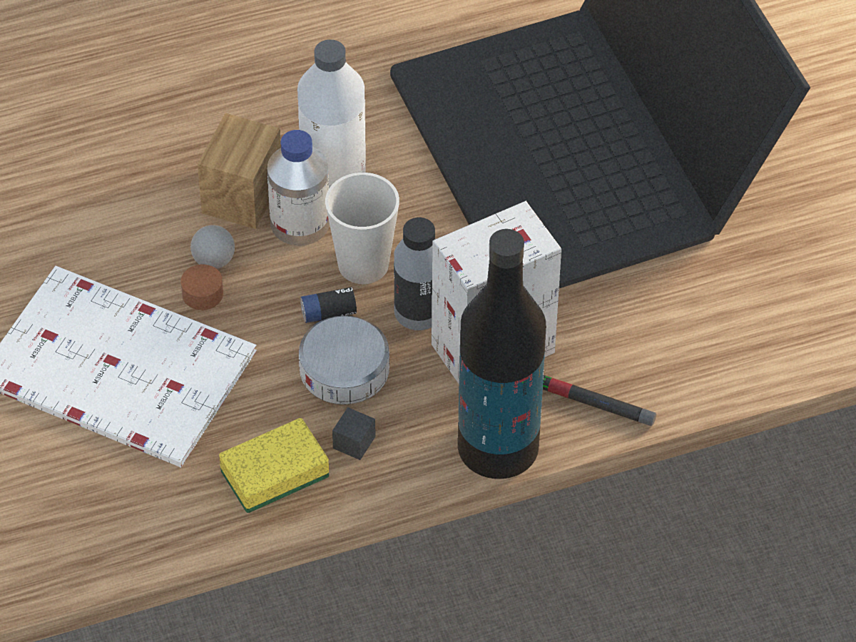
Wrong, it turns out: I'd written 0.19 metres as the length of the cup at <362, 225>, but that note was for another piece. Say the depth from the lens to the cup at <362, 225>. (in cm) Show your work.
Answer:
Real size ~ 11.0 cm
Opposite edges: (362, 172), (362, 283)
Size in the image = 283 - 172 = 111 px
Focal length ~ 3020 px
Distance = focal length * real size / size in the image = 3020 * 11.0 / 111 = 299.3 cm
